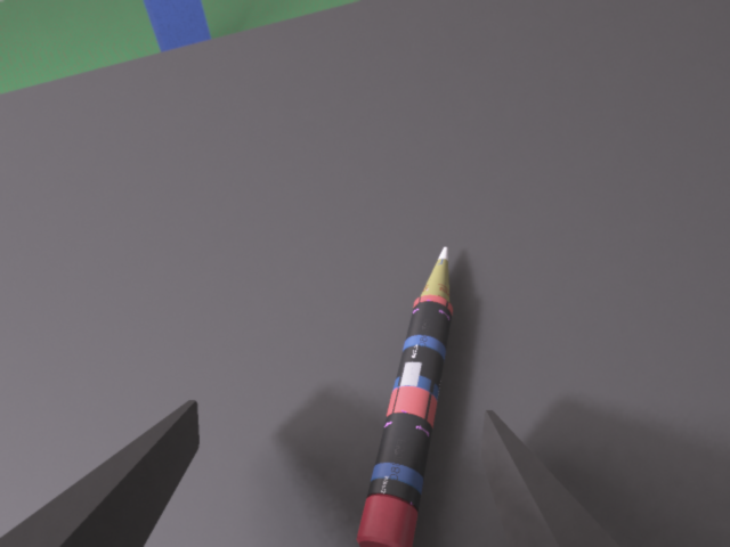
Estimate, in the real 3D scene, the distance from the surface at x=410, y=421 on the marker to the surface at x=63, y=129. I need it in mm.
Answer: around 352 millimeters
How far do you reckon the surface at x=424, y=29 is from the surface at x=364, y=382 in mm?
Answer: around 398 millimeters
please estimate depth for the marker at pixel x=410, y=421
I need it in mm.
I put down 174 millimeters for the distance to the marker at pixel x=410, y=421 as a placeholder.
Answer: around 167 millimeters
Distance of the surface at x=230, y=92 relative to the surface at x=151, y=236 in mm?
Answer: around 177 millimeters
